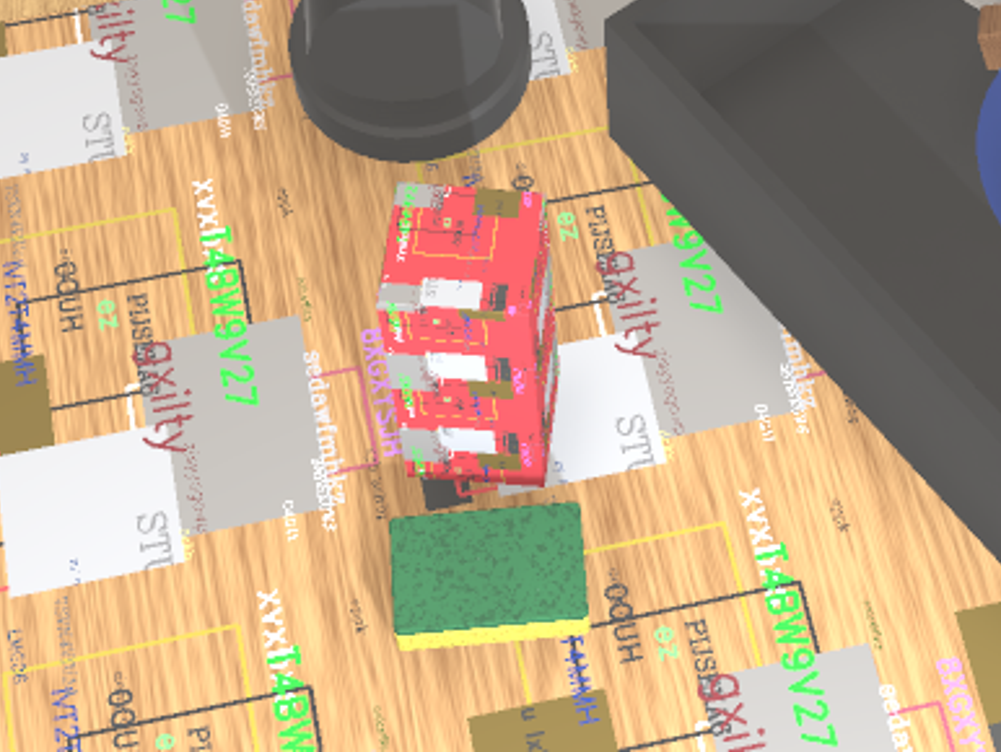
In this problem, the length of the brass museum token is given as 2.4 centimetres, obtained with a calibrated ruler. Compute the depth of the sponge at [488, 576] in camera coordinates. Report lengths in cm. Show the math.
Physical span ≈ 10.1 cm
Endpoints: (393, 584), (584, 567)
Apparent span = √((584 − 393)² + (584 − 567)²) = 192 px
Focal length ≈ 2910 px
Distance = focal length × physical span ÷ apparent span = 2910 × 10.1 ÷ 192 = 153.1 cm
